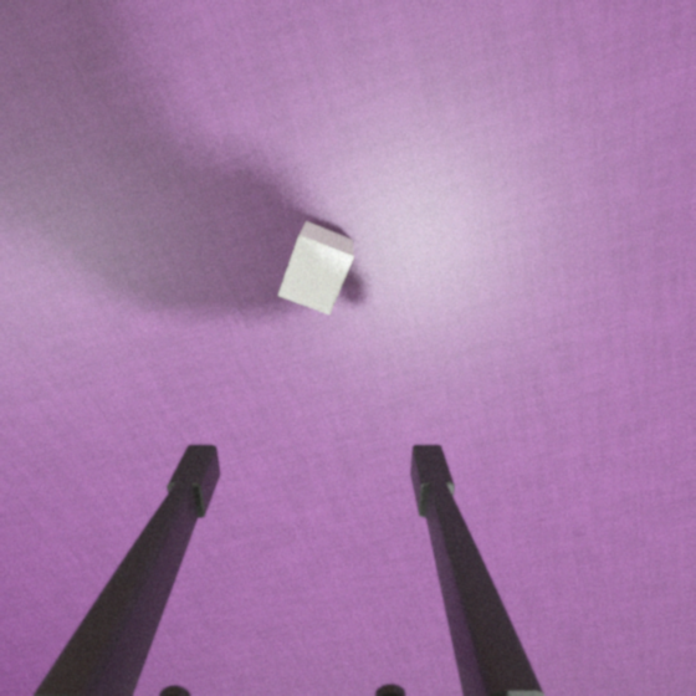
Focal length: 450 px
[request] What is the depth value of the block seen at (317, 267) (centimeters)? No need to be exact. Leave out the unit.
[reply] 22
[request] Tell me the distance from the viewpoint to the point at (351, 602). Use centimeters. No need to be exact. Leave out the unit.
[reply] 38
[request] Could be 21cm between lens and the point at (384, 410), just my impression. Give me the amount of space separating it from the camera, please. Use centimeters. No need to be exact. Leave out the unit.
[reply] 30
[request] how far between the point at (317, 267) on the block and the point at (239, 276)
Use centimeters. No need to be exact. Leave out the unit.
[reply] 6
